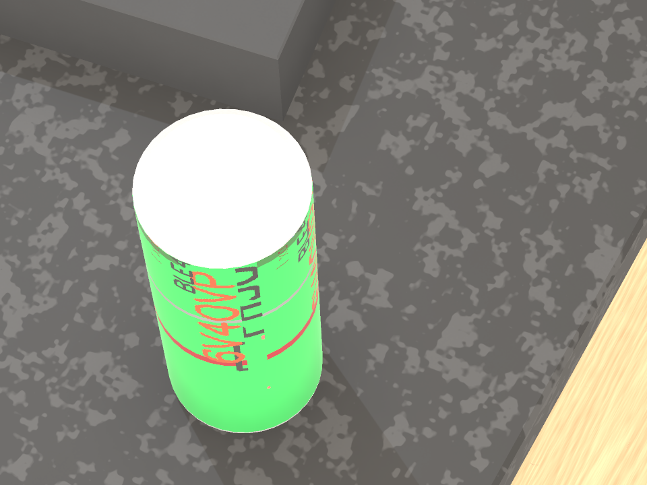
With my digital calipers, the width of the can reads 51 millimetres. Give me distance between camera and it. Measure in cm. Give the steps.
Physical span ≈ 5.1 cm (as stated)
Opposite edges: (150, 280), (317, 261)
Span in pixels = √((317 - 150)² + (280 - 261)²) = 168 px
Focal length ≈ 2250 px
Distance = focal length × physical span / span in pixels = 2250 × 5.1 / 168 = 68.3 cm
